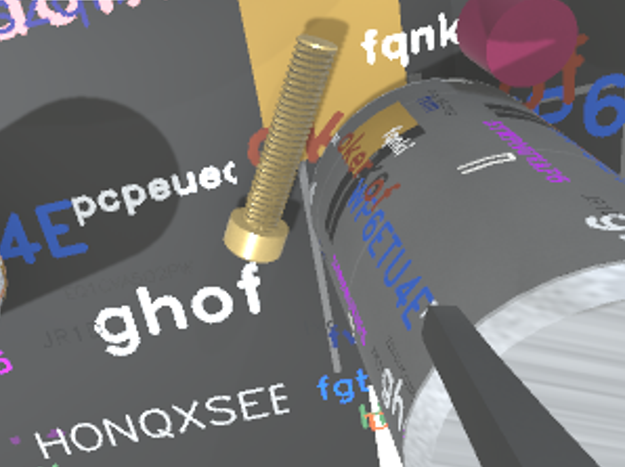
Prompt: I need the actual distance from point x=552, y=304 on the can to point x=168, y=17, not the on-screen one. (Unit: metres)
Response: 0.127 m

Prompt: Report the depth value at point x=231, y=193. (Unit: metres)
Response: 0.226 m

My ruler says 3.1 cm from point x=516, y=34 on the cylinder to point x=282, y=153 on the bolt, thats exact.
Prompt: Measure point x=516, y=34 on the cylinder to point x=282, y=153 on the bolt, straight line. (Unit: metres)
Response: 0.031 m

